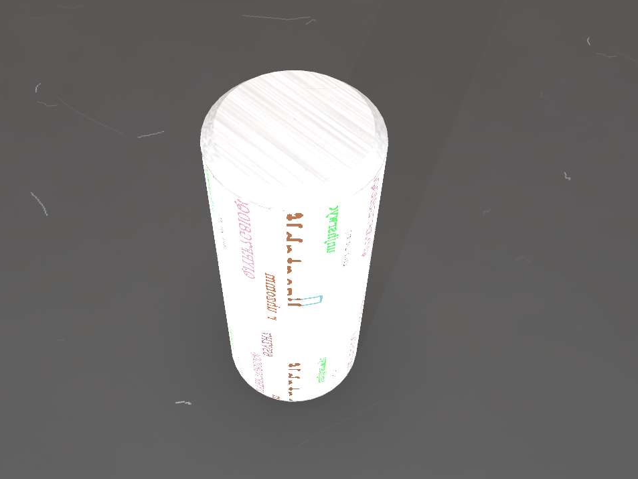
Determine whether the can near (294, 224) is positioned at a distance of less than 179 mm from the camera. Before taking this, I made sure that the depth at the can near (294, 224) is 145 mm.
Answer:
Yes.
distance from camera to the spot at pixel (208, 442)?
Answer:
Roughly 212 mm.
